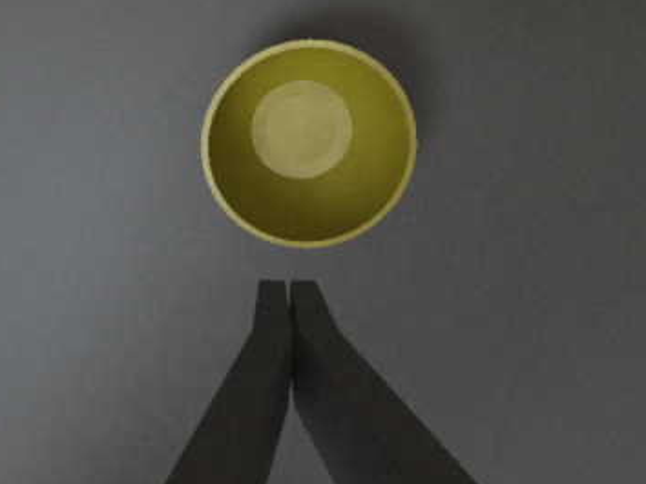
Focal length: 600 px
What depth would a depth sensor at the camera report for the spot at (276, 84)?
It's 0.29 meters away.
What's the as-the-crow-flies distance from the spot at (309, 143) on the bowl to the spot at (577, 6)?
I'd say 0.14 meters.
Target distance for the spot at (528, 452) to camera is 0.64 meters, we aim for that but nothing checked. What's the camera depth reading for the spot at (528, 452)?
Around 0.4 meters.
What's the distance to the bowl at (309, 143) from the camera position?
Maybe 0.31 meters.
